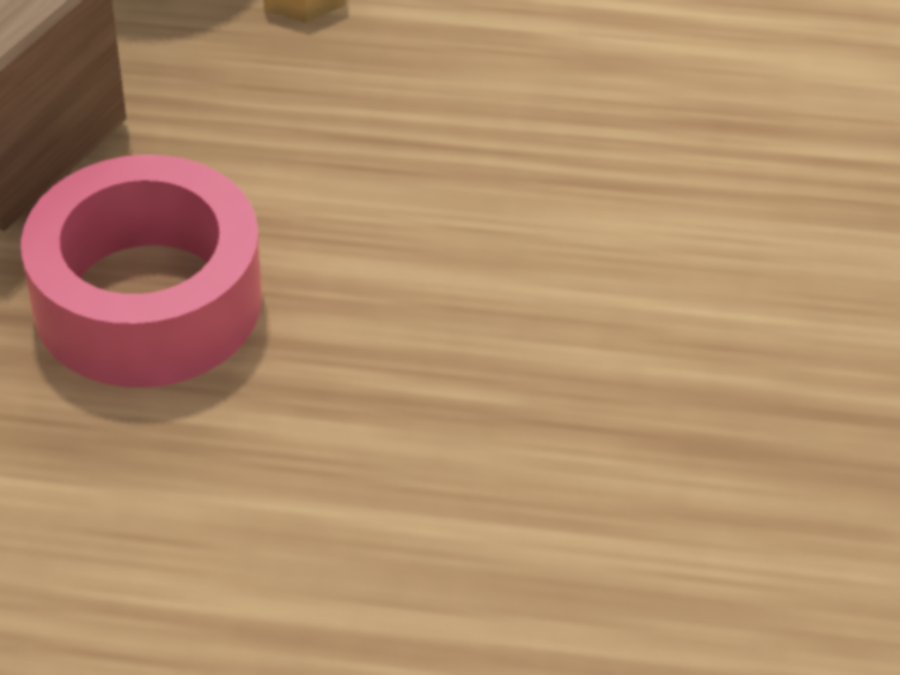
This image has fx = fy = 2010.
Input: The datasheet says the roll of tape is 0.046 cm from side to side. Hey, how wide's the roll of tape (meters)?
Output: It looks closer to 0.046m, so I'd double-check that 0.046 cm.
